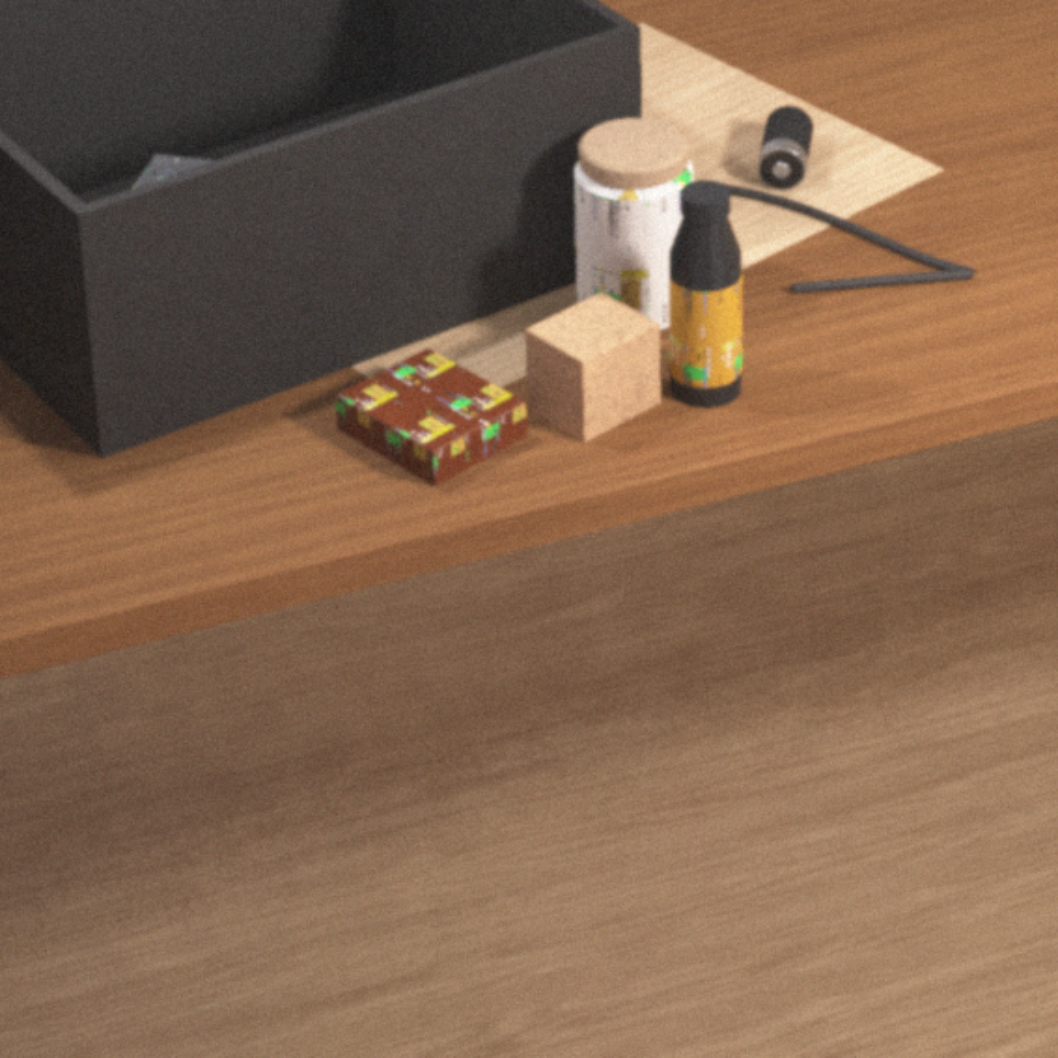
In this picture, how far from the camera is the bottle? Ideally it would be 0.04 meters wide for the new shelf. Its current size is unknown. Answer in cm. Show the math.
True size ≈ 4.4 cm
Edges: (668, 293), (741, 293)
Size in the image = 741 - 668 = 73 px
Focal length ≈ 3620 px
Distance from the camera = focal length × true size / size in the image = 3620 × 4.4 / 73 = 218.2 cm
